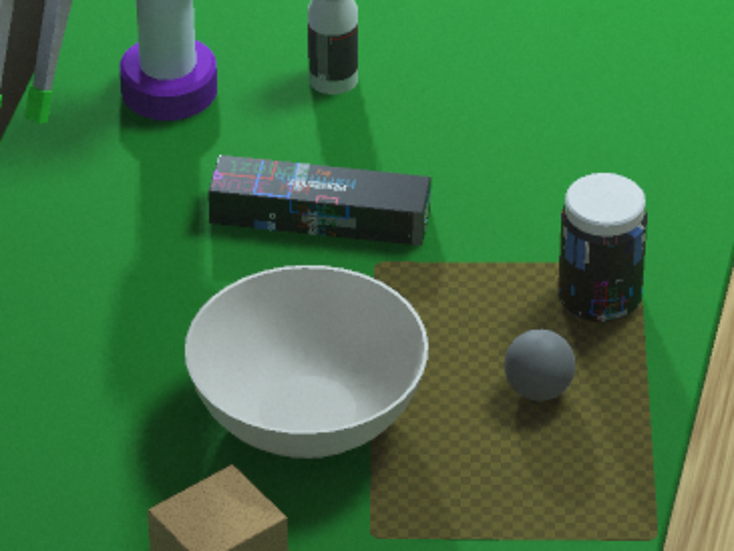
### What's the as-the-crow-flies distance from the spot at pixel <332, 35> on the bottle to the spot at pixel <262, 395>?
0.39 m

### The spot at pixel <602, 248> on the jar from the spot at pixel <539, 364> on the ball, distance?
0.11 m

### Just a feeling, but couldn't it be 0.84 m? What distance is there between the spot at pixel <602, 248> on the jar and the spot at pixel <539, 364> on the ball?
0.11 m

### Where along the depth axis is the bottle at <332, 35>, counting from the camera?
3.06 m

